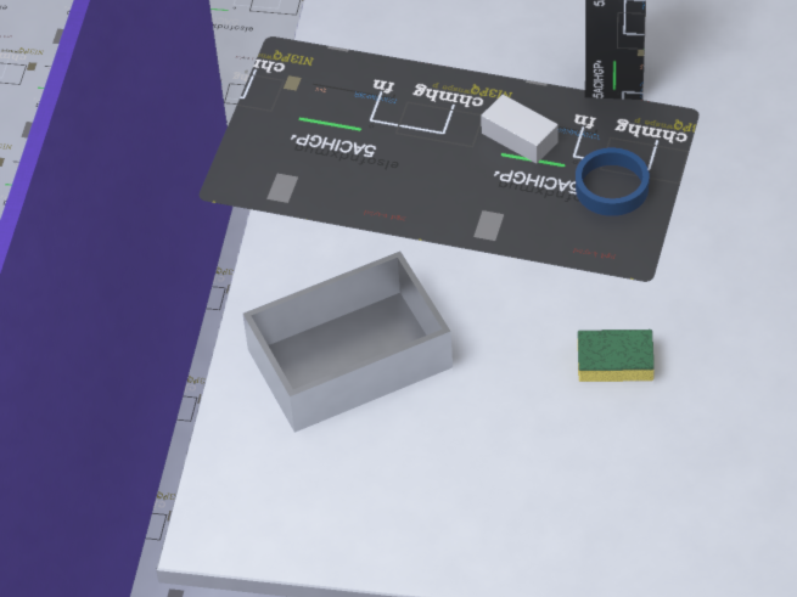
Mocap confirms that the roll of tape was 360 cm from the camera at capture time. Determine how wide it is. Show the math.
Depth ≈ 360.0 cm (your figure)
Endpoints: (576, 182), (647, 182)
Apparent size = 647 − 576 = 71 px
Focal length ≈ 2750 px
Physical size = depth × apparent size ÷ focal length = 360.0 × 71 ÷ 2750 = 9.3 cm
